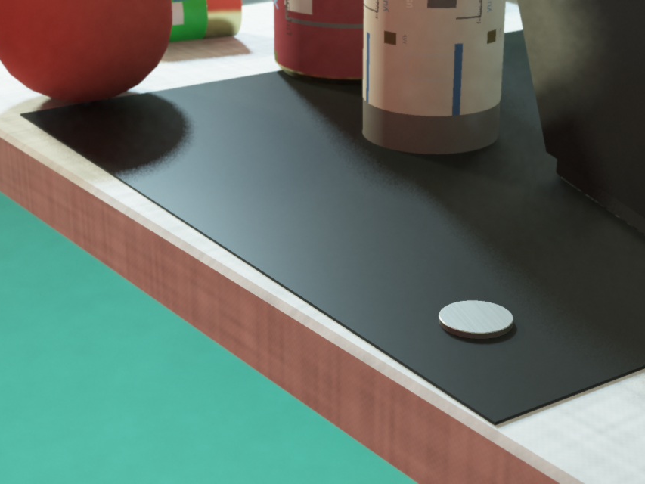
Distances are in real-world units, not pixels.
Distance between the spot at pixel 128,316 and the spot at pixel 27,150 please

1627mm

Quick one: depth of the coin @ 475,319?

339mm

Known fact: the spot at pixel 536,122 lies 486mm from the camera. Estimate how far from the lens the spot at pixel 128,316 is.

1982mm

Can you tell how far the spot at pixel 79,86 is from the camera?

488mm

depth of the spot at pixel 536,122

486mm

